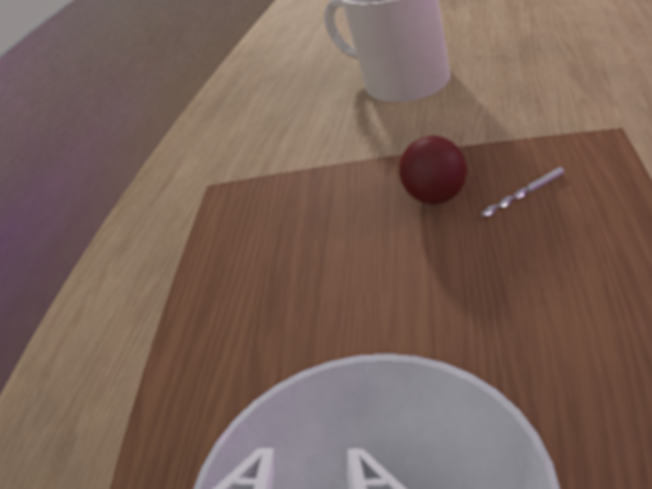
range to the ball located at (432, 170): 11 inches
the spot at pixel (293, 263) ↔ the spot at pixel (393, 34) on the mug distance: 8 inches
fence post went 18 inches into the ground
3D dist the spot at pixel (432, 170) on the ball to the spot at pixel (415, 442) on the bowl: 6 inches
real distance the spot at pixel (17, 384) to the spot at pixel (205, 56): 27 inches
